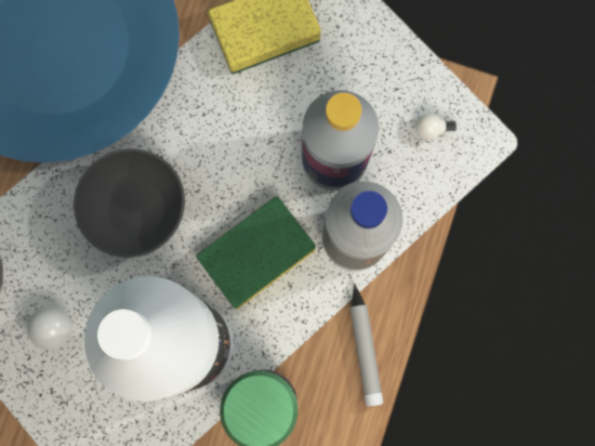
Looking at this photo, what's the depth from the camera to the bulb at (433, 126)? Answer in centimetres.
79.9 cm.
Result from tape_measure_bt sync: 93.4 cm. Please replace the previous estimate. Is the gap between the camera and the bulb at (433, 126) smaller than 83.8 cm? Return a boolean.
False
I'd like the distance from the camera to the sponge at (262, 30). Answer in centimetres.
95.3 cm.
